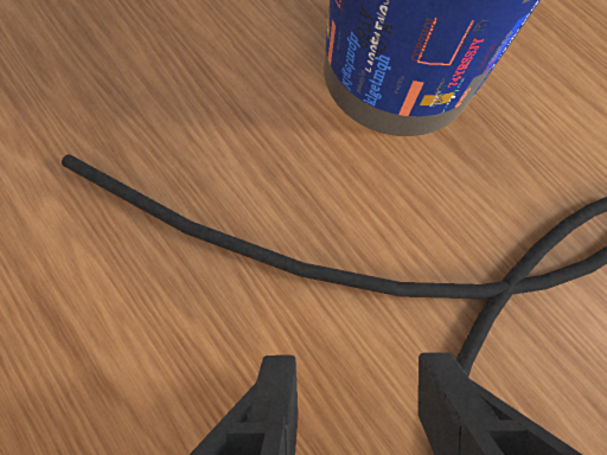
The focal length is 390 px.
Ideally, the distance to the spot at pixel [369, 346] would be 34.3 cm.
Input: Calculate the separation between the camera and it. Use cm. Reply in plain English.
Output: 14.3 cm, roughly.
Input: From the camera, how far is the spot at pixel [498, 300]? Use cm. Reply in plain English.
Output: The camera is 14.4 cm from the spot at pixel [498, 300].
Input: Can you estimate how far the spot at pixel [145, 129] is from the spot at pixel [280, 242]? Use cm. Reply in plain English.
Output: Roughly 7.7 cm in a straight line.
